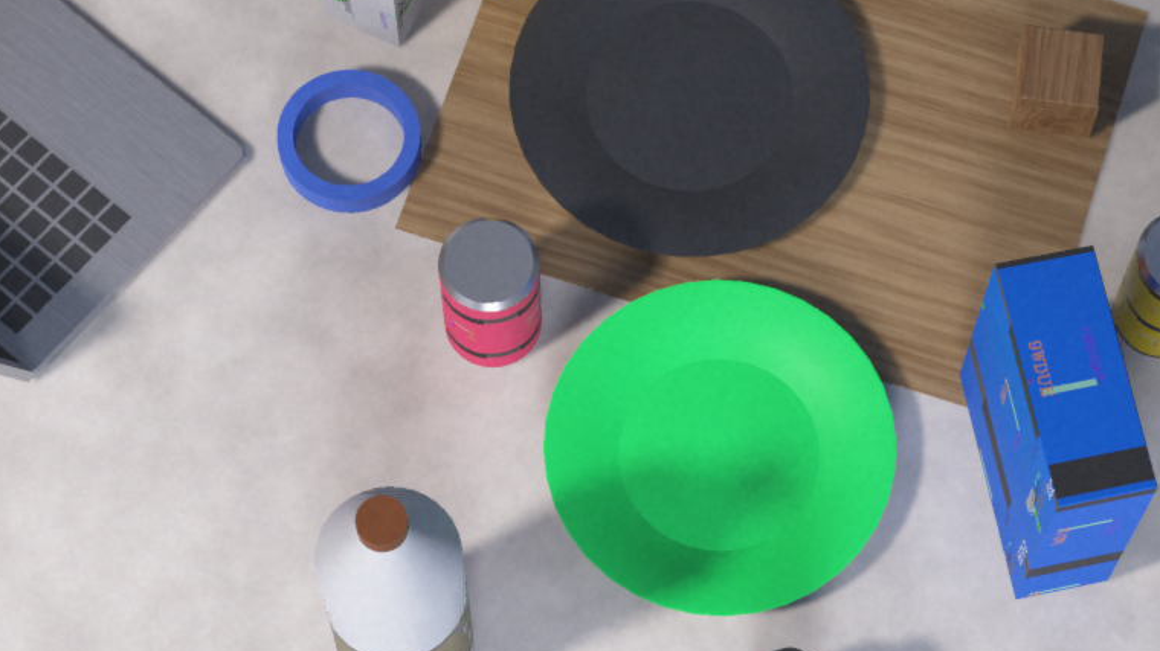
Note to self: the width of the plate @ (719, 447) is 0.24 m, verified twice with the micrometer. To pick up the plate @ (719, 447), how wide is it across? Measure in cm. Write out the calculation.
Physical size = 24.0 cm, as given
There's nothing to calculate: the width is 24.0 cm.
